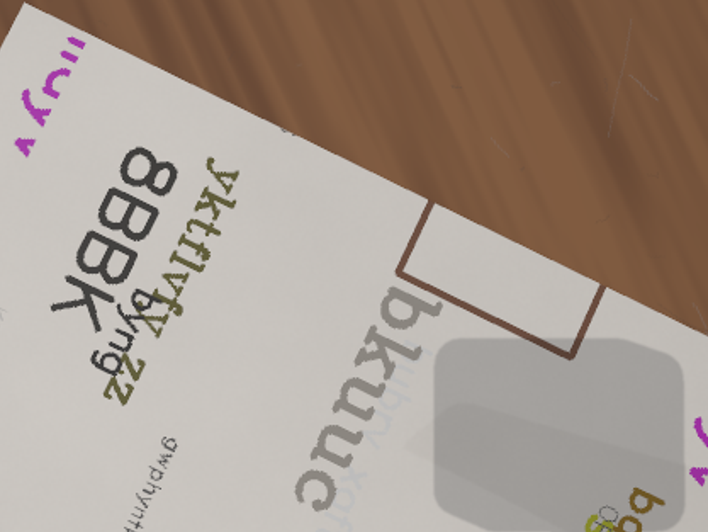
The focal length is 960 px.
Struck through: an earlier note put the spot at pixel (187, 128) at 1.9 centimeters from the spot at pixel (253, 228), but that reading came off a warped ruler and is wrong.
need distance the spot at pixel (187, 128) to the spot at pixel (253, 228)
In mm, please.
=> 24 millimeters
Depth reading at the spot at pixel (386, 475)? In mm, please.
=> 193 millimeters
